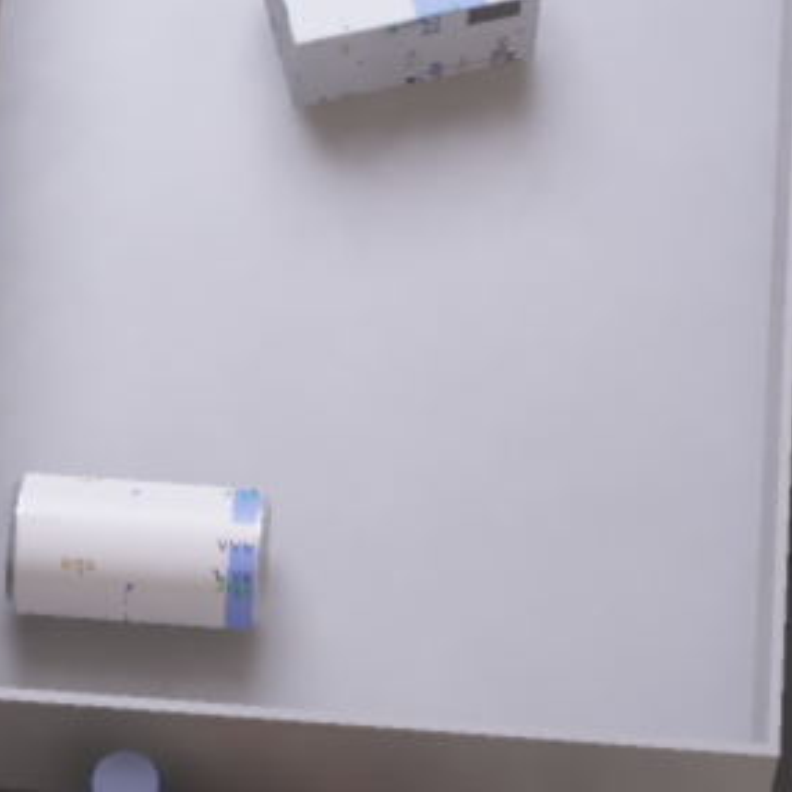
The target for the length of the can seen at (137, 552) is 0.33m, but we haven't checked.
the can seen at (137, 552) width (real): 0.06m
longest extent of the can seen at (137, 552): 0.12m
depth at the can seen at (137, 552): 3.03m
